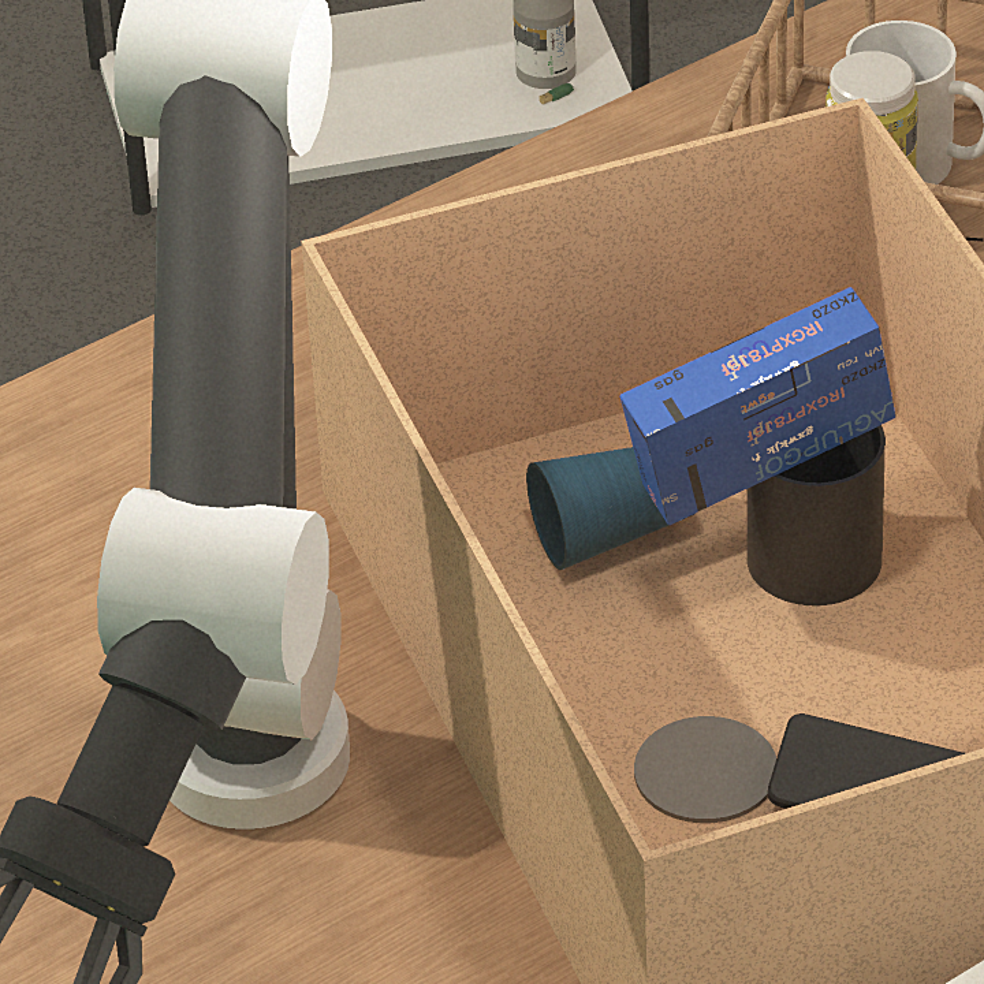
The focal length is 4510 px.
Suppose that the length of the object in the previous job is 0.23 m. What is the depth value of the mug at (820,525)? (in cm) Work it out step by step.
True span ≈ 8.9 cm
Edge pixels: (746, 515), (882, 515)
Apparent span = 882 - 746 = 136 px
Depth = focal length * true span / apparent span = 4510 * 8.9 / 136 = 295.1 cm
